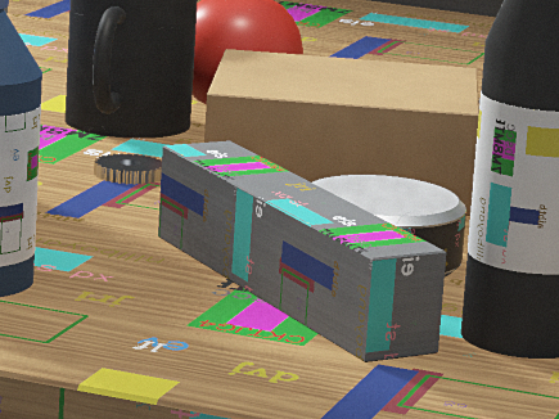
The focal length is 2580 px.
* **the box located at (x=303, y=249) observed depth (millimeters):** 1187
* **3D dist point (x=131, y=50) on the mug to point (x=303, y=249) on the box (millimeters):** 344
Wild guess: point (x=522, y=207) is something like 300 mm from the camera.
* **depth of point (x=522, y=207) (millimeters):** 1150
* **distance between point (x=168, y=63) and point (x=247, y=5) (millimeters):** 79
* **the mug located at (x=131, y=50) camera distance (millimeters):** 1498
